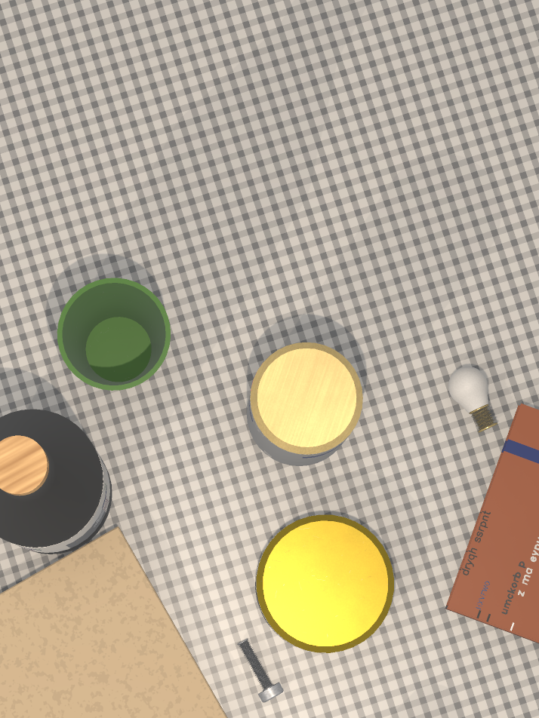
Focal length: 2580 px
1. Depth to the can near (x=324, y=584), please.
approx. 1.58 meters
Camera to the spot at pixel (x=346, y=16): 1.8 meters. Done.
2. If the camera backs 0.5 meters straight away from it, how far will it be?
2.3 meters
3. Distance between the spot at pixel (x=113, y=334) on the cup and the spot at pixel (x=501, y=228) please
approx. 0.28 meters
